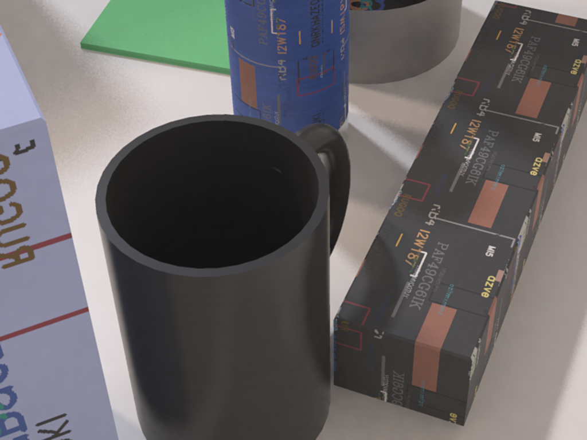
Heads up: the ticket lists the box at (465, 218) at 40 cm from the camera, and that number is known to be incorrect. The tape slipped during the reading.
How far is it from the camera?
41.9 cm
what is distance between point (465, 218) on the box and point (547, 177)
4.6 cm
